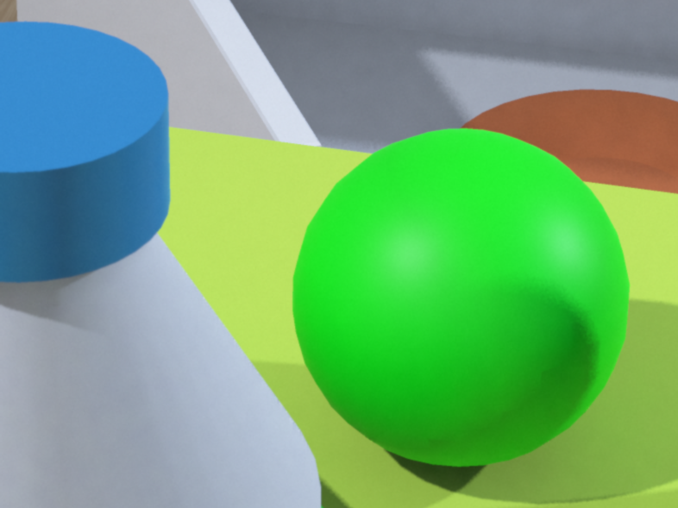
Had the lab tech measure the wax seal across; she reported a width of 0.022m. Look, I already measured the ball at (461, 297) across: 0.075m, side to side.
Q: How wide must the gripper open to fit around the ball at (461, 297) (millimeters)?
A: 75 millimetres
